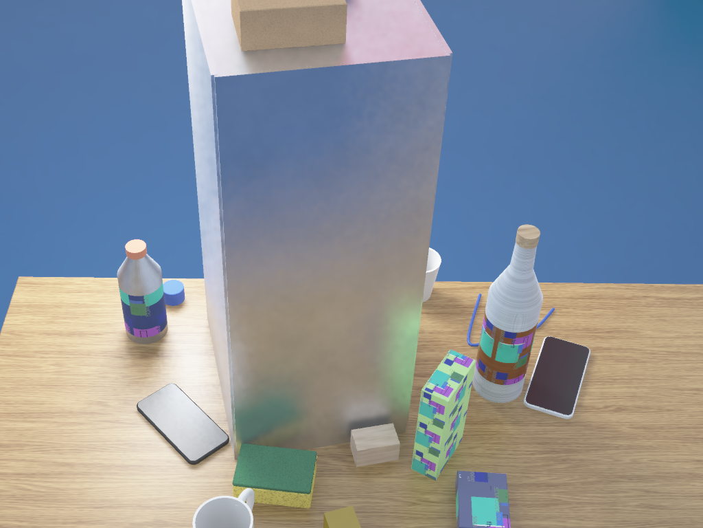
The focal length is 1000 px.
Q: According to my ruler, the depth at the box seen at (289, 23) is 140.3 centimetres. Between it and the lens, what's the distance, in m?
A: 1.403 m.
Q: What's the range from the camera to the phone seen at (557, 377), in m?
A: ~2.111 m.
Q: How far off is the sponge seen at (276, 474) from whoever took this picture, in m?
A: ~1.847 m.
